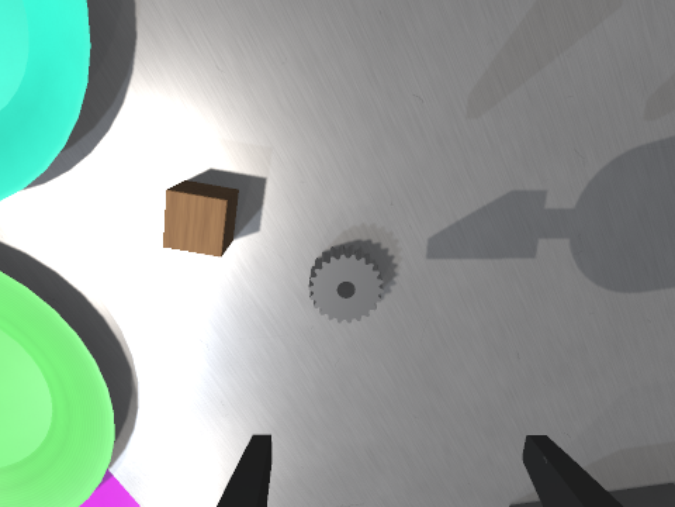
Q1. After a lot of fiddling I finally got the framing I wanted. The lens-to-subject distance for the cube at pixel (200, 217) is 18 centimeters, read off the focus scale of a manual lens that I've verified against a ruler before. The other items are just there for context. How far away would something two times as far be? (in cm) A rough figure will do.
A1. 36 centimeters

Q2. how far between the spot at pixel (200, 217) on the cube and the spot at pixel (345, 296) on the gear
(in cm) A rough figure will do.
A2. 8 centimeters

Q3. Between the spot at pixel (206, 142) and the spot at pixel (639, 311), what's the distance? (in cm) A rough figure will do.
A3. 23 centimeters

